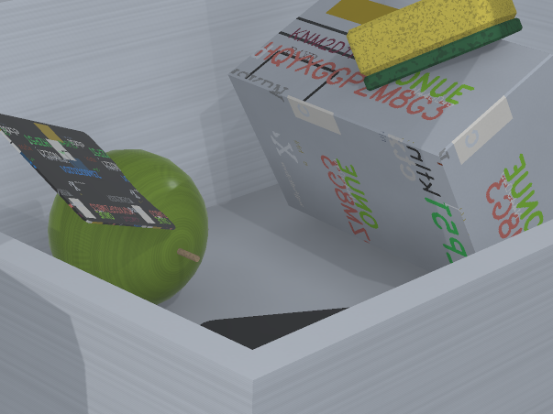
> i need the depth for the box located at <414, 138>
The distance from the camera to the box located at <414, 138> is 58.6 cm.
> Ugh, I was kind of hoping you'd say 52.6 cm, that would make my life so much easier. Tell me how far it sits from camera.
The distance from the camera to the box located at <414, 138> is 58.6 cm.
